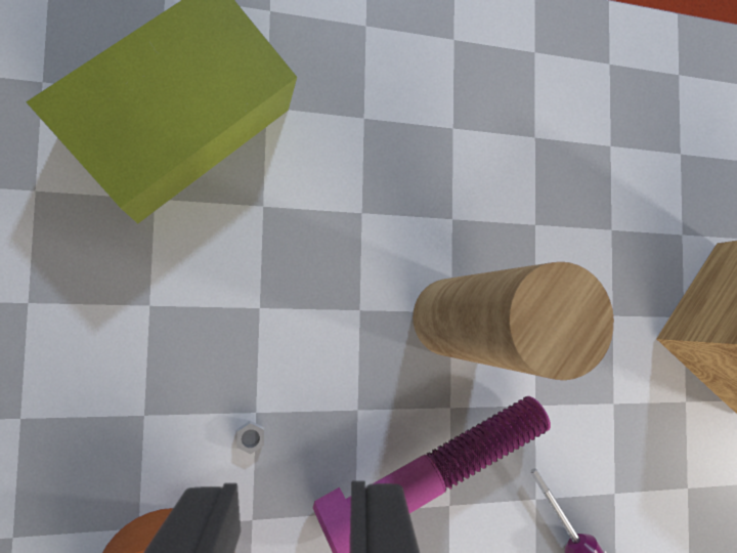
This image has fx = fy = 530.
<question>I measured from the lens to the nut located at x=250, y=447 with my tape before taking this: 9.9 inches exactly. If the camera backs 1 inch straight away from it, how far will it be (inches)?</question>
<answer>10.9 inches</answer>
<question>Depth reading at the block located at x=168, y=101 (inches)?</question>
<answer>8.6 inches</answer>
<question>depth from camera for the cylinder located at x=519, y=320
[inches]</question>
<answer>7.2 inches</answer>
